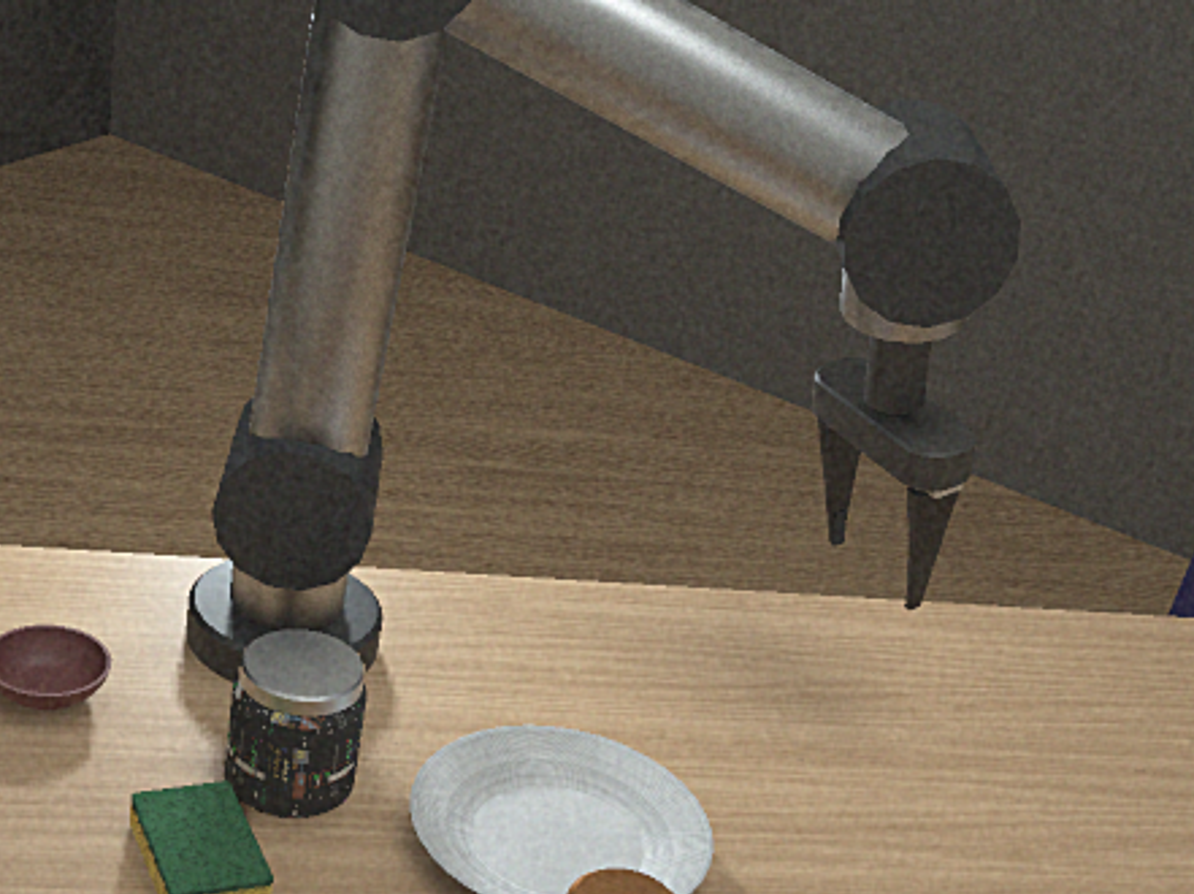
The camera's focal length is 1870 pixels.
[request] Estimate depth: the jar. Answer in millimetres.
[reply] 1153 mm
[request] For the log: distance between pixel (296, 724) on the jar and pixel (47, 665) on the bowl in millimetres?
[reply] 231 mm
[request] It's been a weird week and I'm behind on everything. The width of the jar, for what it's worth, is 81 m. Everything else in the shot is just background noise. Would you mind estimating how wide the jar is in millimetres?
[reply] About 81 mm, going by the photo. Is 81 m a typo?
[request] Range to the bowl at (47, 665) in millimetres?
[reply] 1280 mm
